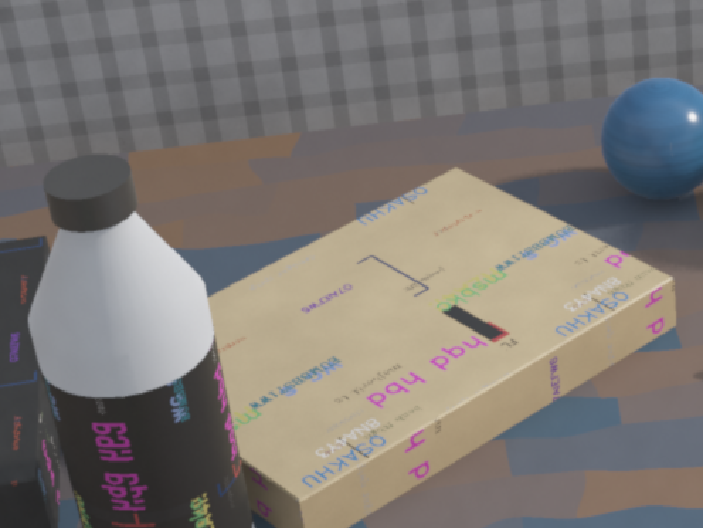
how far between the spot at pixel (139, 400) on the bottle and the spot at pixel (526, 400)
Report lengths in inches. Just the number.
7.5
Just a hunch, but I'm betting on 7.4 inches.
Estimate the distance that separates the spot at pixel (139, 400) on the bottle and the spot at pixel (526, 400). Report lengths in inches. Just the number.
7.5
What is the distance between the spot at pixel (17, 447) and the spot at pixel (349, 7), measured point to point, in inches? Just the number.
14.4
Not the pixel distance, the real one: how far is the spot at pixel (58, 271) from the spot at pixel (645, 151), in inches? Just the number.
13.1
